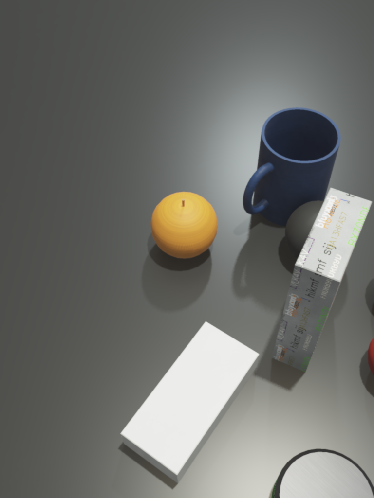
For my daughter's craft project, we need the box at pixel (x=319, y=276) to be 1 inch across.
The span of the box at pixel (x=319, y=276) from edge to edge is 1.4 inches.
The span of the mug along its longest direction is 5.3 inches.
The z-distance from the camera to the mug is 24 inches.
